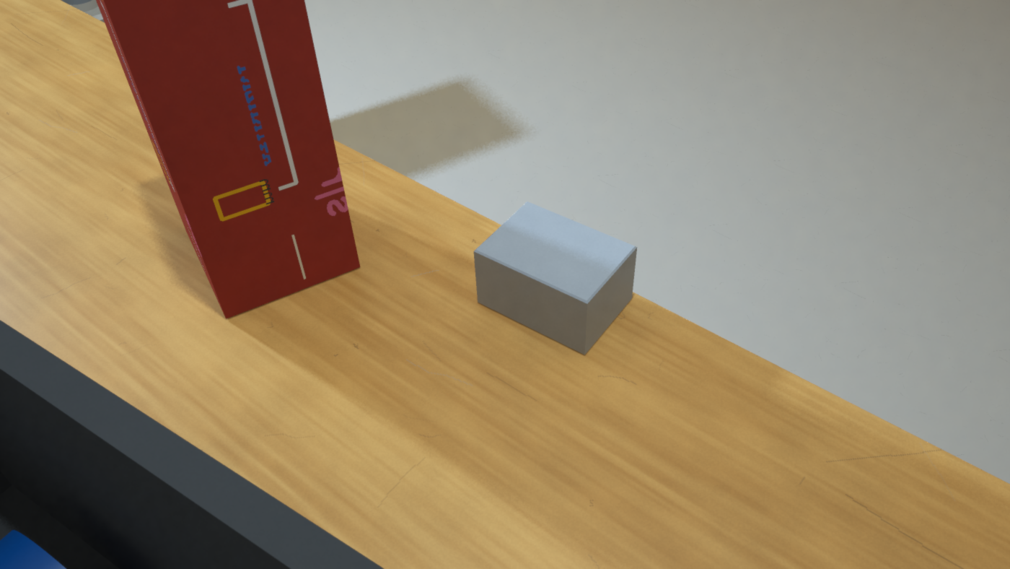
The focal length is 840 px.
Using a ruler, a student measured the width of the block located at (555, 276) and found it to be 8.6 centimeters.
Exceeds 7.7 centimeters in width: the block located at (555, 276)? yes
